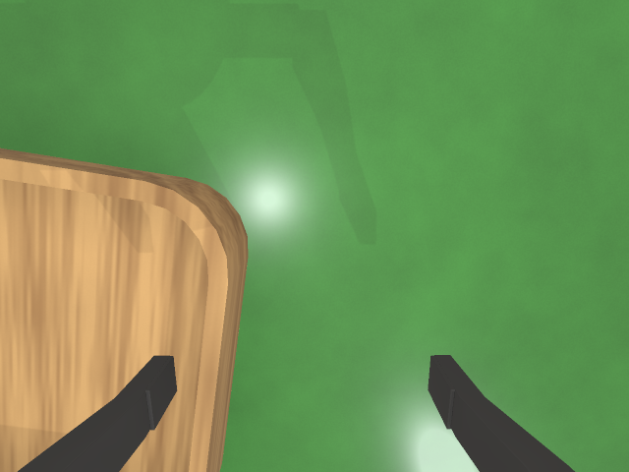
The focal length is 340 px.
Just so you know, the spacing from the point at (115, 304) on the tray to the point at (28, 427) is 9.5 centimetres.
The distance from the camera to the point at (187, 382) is 19.1 centimetres.
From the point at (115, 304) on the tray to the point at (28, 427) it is 9.5 centimetres.
